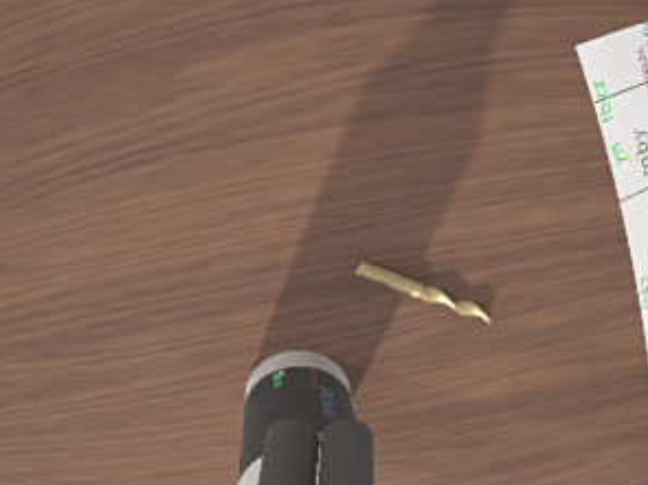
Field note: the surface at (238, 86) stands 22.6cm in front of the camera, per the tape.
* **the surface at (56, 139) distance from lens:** 22.6cm
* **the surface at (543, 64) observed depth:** 23cm
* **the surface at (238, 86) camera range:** 22.6cm
